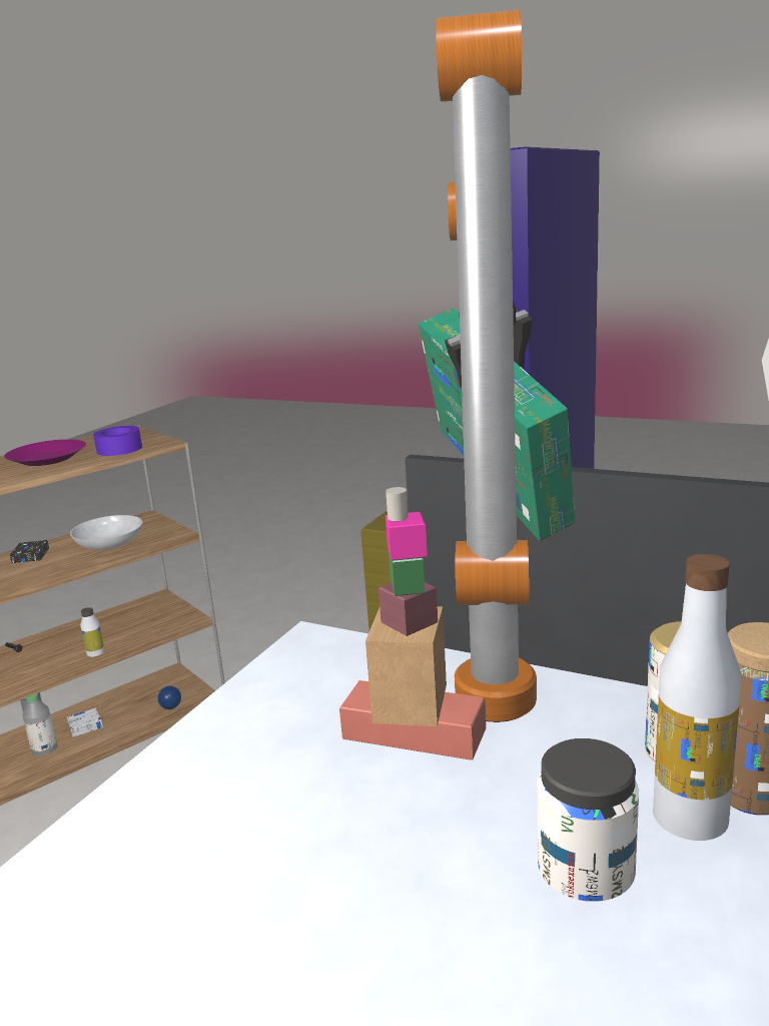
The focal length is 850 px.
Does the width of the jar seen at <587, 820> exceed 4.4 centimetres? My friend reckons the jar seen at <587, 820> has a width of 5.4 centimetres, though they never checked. Yes.
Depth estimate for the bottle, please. Maybe 64.6 centimetres.
